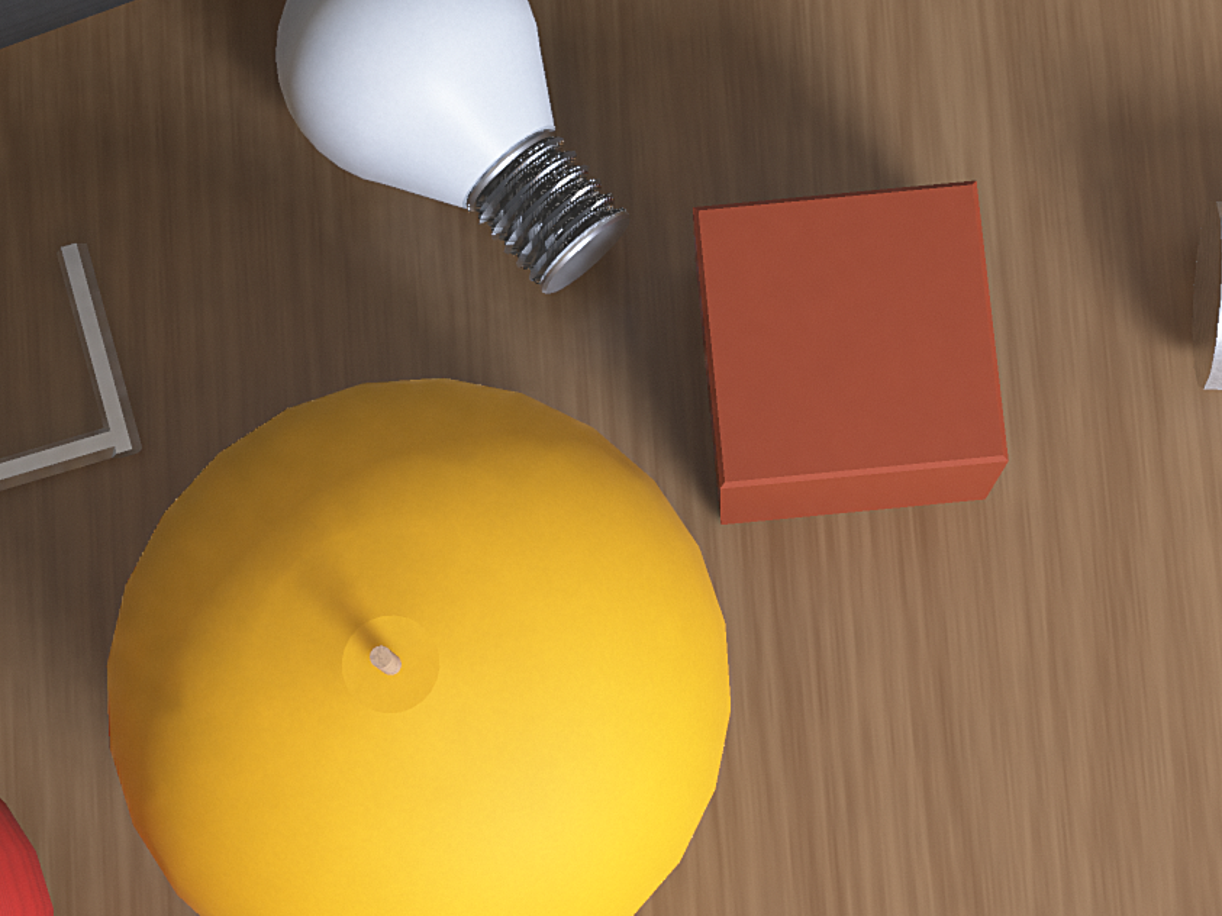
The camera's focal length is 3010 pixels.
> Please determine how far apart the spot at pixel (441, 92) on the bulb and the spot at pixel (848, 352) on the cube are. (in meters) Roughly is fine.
~0.07 meters.
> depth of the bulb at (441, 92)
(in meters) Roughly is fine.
~0.41 meters.
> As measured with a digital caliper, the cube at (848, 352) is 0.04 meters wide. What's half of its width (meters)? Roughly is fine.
0.02 meters.
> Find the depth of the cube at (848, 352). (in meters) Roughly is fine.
~0.42 meters.
